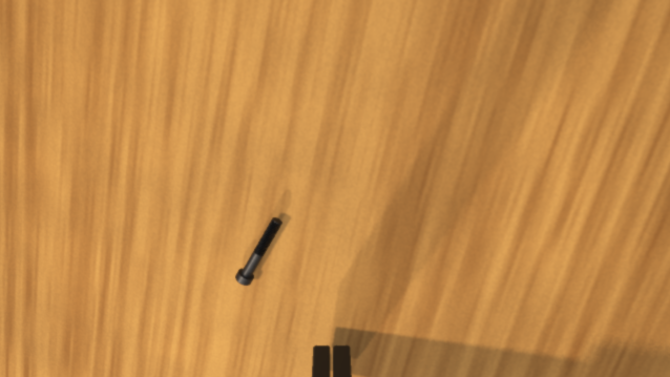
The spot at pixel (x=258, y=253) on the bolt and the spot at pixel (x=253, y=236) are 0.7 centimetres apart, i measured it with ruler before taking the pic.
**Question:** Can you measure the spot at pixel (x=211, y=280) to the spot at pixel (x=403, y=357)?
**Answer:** Approx. 7.2 centimetres.

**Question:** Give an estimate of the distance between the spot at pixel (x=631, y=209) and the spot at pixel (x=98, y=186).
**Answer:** Approx. 17.1 centimetres.

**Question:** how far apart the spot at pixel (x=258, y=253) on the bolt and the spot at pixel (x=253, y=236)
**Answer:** 0.7 centimetres.

